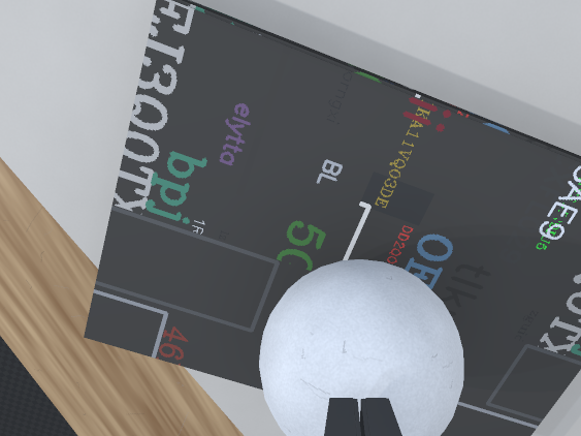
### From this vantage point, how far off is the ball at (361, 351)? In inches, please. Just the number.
5

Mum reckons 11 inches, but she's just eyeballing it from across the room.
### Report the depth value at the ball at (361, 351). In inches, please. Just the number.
5

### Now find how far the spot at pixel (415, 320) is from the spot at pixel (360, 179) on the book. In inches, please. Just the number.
2.2

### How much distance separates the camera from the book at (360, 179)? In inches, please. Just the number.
6.6

